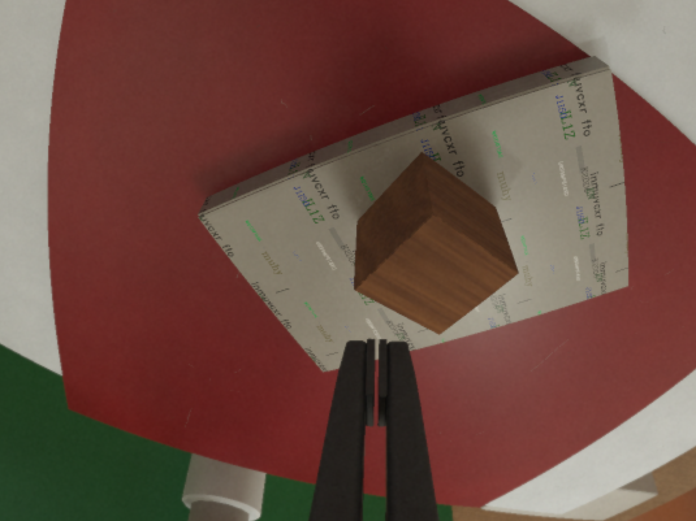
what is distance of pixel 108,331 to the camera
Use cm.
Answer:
Around 27.1 centimeters.
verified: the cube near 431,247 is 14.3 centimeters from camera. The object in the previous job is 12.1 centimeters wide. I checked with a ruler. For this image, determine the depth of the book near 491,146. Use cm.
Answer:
Around 16.2 centimeters.
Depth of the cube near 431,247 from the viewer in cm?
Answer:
14.3 centimeters.
